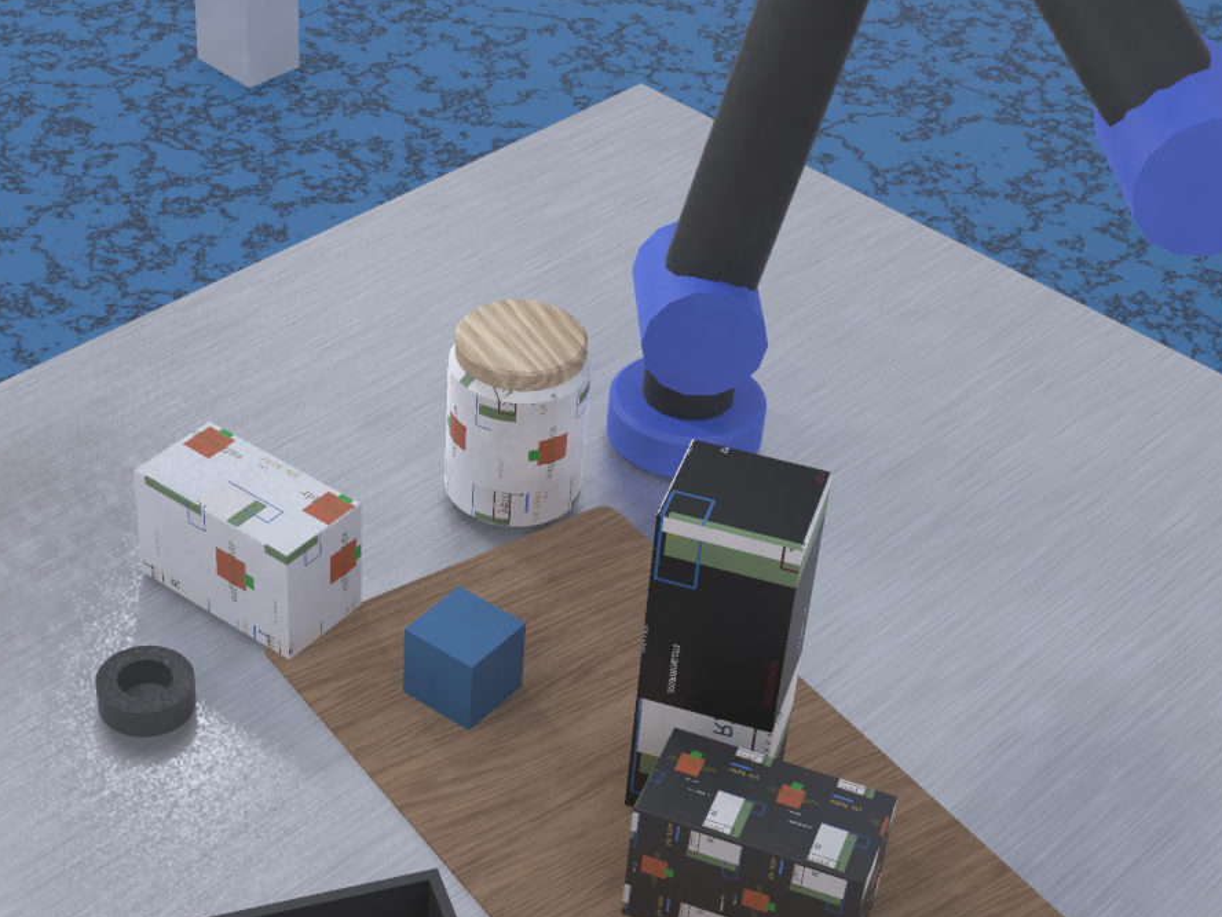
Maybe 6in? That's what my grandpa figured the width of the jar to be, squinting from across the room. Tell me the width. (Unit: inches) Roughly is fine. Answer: 3in.
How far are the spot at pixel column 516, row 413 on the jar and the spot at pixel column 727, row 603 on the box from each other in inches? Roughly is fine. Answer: 11in.
